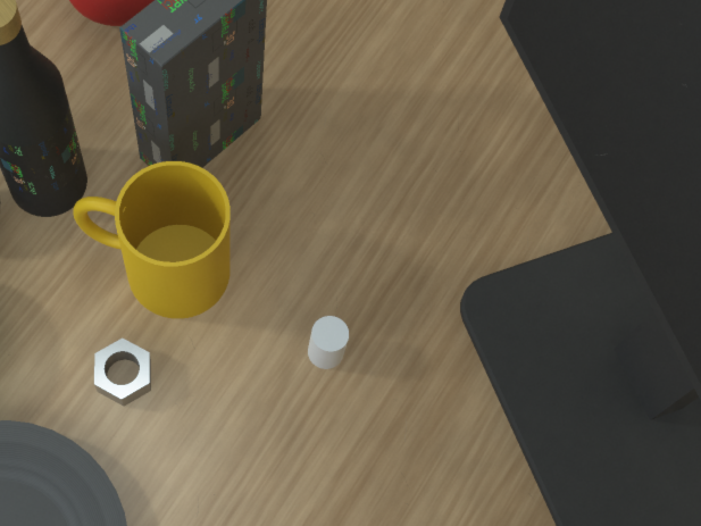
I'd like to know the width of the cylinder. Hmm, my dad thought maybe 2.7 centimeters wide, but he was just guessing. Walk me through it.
Depth: about 79.1 cm
Endpoints: (310, 337), (345, 346)
Apparent size = sqrt((345 - 310)^2 + (346 - 337)^2) = 36 px
Focal length: about 1150 px
Actual size = depth * apparent size / focal length = 79.1 * 36 / 1150 = 2.5 cm
